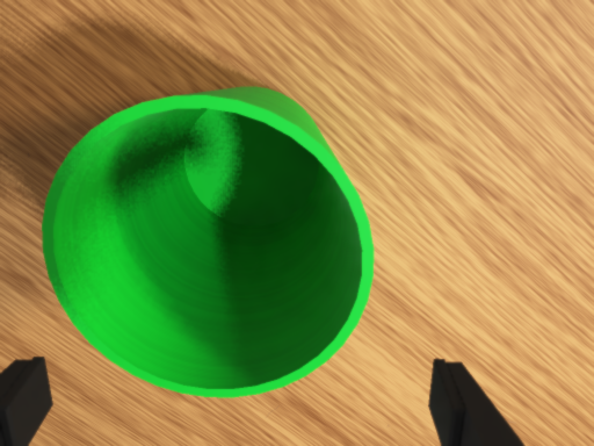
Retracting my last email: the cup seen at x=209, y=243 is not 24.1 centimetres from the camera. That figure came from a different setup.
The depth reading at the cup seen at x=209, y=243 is 22.4 centimetres.
